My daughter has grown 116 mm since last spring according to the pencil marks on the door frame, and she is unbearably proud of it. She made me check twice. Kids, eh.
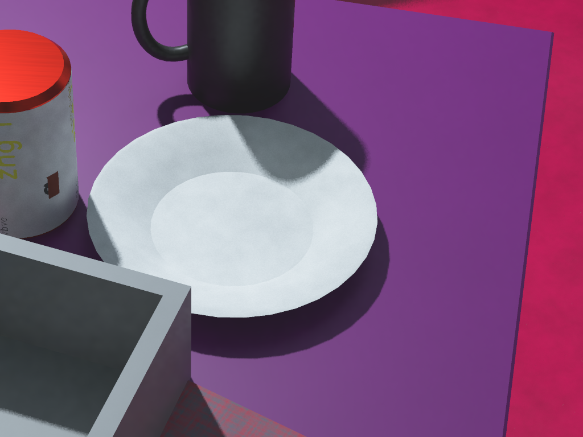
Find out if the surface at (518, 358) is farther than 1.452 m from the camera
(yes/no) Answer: Yes.
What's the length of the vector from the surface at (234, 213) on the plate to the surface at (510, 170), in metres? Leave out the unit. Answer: 0.185
